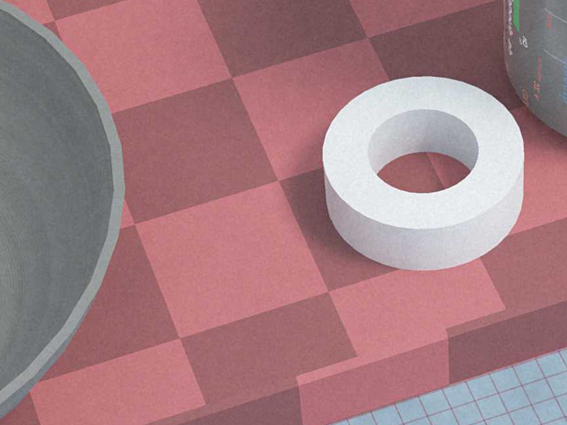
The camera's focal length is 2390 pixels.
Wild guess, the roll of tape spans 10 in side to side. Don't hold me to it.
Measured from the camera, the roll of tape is 26 in away.
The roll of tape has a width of 2 in.
